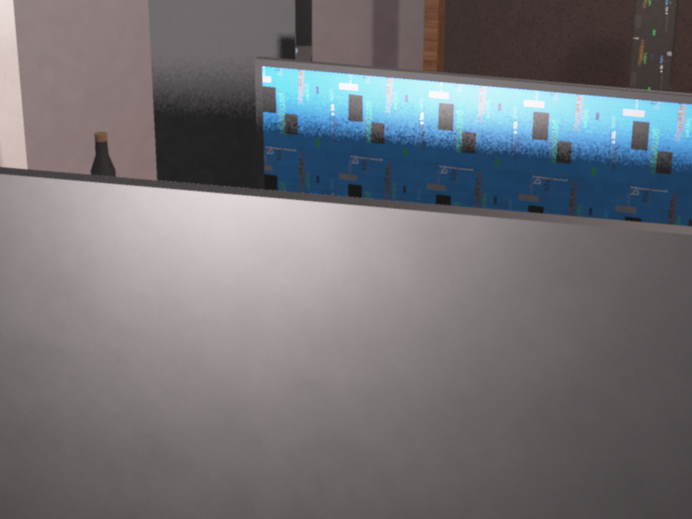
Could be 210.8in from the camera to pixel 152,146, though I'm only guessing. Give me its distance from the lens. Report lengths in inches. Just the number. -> 192
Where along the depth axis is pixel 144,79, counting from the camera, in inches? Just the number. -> 187.8
